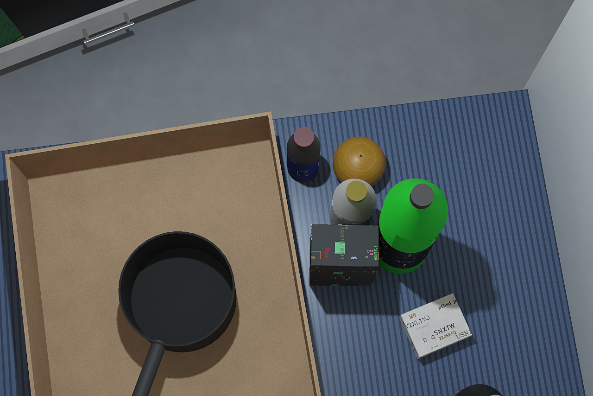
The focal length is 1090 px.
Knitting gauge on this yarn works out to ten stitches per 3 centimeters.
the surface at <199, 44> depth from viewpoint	253 centimeters.
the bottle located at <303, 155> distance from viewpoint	161 centimeters.
